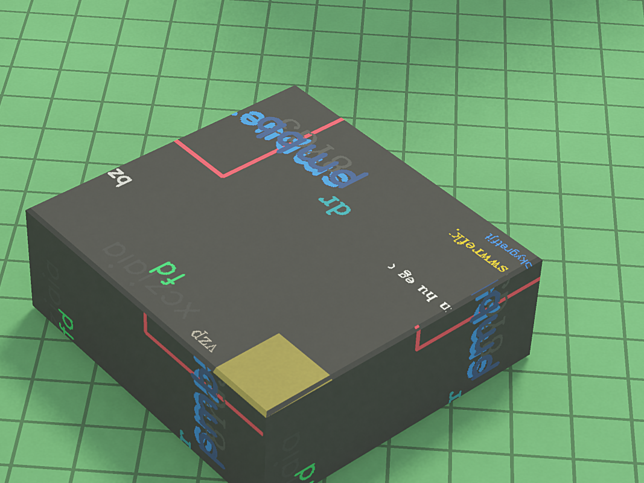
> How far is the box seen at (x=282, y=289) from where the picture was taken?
Around 0.427 m.
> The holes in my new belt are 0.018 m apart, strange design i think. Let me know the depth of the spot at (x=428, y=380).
It's roughly 0.433 m from the lens.
